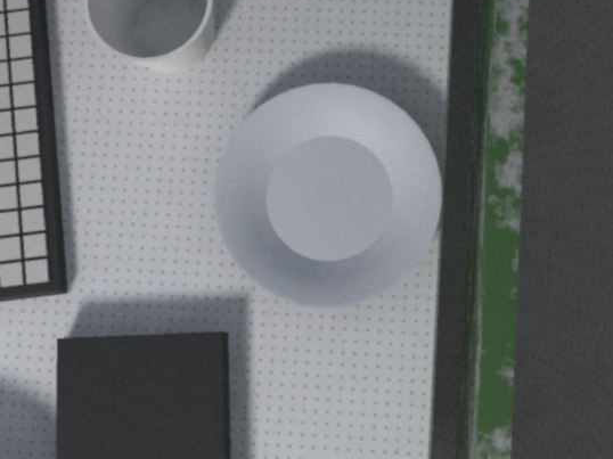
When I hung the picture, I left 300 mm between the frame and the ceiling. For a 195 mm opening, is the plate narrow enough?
yep
